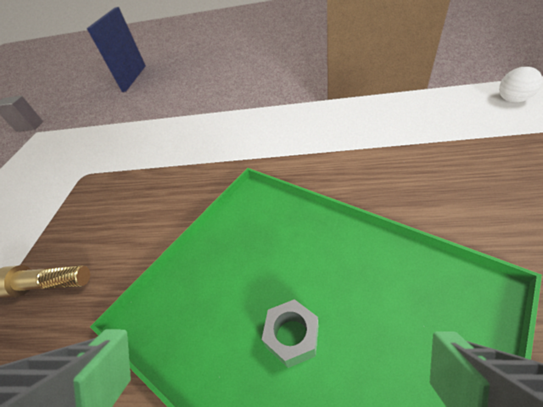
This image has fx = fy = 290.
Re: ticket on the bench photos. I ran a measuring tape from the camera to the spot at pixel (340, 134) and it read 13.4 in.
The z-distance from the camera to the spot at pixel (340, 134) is 13.4 in.
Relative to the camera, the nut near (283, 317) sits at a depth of 7.7 in.
